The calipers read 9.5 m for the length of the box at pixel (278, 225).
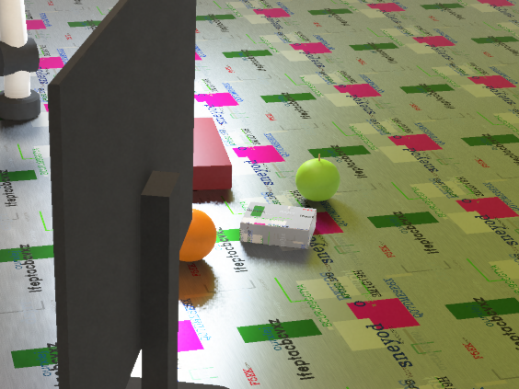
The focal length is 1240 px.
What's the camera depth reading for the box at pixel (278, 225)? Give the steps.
9.5 m can't be right, so I'll go by the picture.
Physical span ≈ 9.5 cm
Edge pixels: (241, 221), (313, 229)
Apparent span = √((313 − 241)² + (229 − 221)²) = 72 px
Distance from the camera = focal length × physical span / apparent span = 1240 × 9.5 / 72 = 163.6 cm
